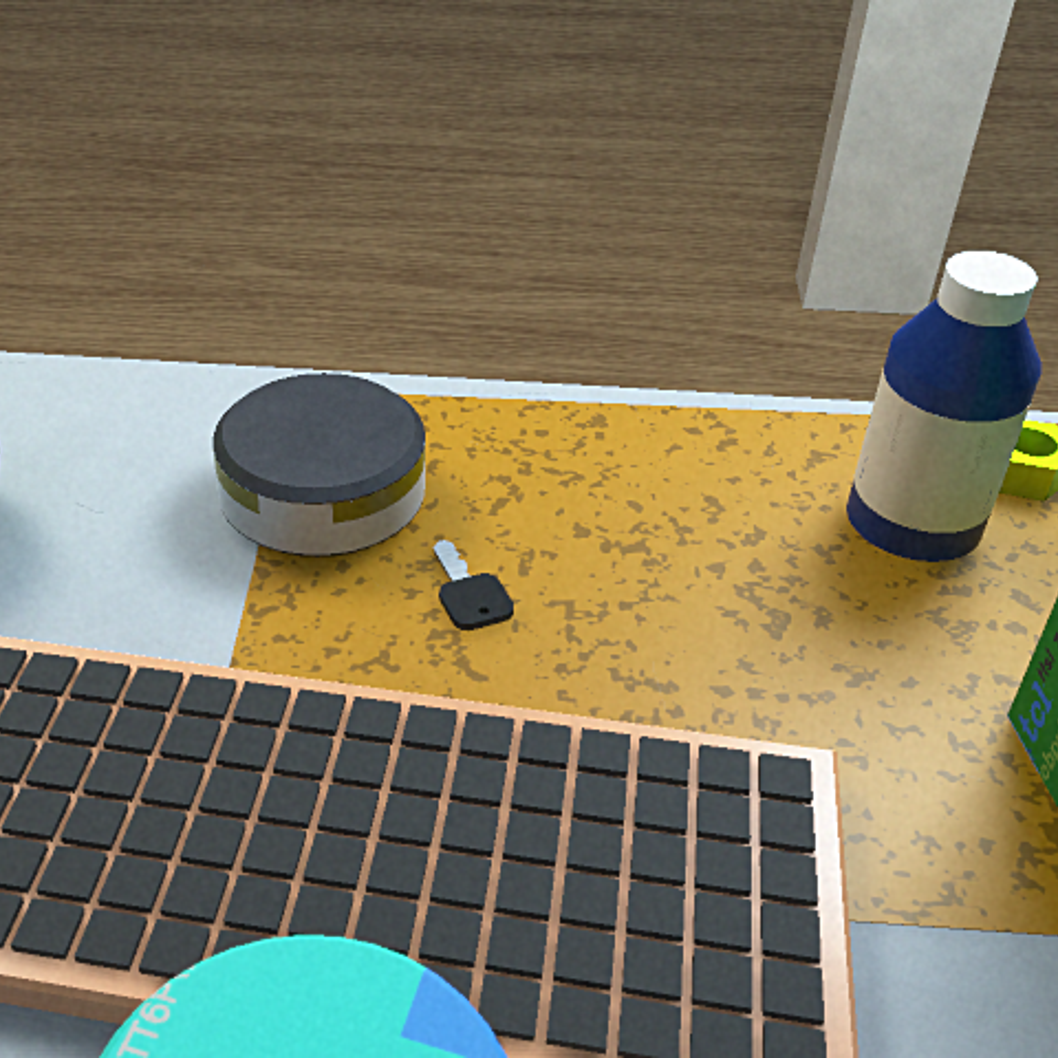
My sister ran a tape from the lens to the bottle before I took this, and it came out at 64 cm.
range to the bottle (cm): 64
